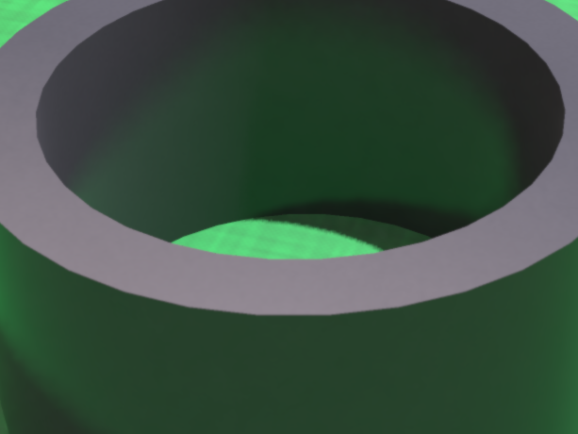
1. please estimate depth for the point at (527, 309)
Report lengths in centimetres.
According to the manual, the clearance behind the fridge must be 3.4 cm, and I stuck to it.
Approx. 19.6 cm.
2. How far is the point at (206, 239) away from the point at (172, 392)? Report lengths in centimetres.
Approx. 8.3 cm.
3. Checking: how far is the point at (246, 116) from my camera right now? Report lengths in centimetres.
Approx. 27 cm.
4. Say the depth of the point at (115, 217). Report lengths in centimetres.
Approx. 26.3 cm.
